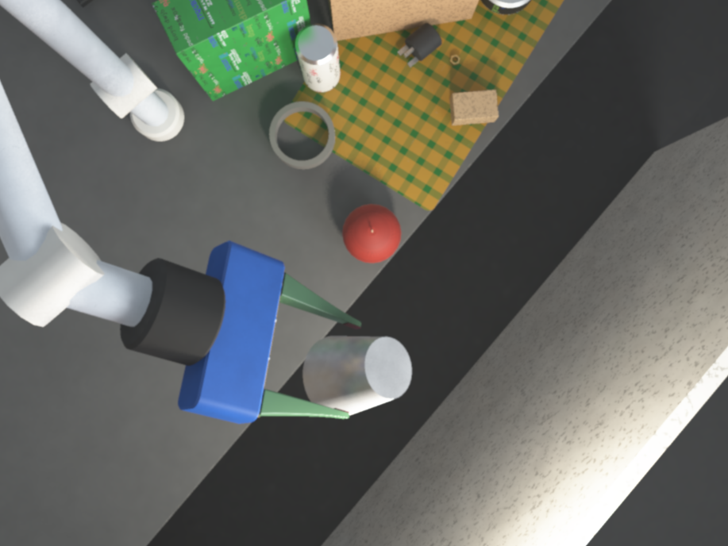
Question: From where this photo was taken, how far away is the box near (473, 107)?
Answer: 102.3 centimeters

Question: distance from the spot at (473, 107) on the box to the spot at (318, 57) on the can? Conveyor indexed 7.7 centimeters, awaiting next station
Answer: 23.6 centimeters

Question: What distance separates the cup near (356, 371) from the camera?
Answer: 65.5 centimeters

